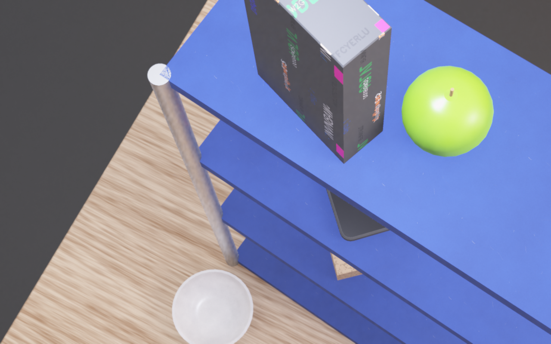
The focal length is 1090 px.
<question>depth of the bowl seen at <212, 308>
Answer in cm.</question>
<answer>I'd estimate 135.9 cm.</answer>
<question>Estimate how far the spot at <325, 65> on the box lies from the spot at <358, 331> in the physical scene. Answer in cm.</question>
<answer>Somewhere around 71.2 cm.</answer>
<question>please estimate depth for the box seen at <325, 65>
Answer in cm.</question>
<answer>It's 67 cm away.</answer>
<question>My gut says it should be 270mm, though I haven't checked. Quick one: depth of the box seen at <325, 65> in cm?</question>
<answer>Roughly 67 cm from the viewpoint.</answer>
